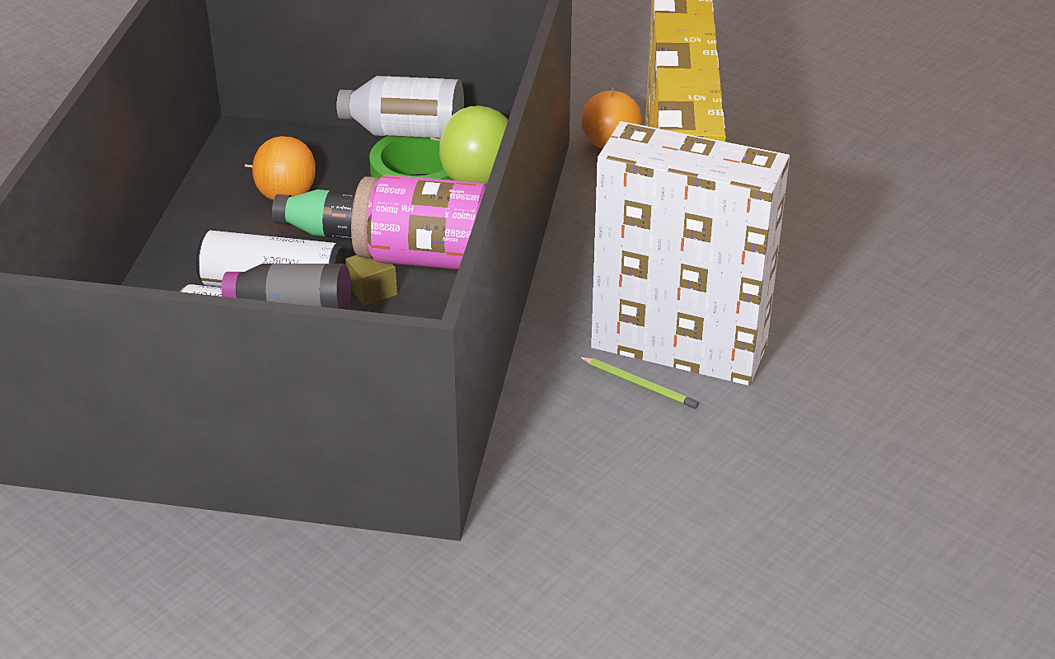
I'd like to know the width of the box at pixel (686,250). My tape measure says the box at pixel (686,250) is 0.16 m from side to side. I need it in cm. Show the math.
True size = 16.0 cm, as given
So the width is 16.0 cm.
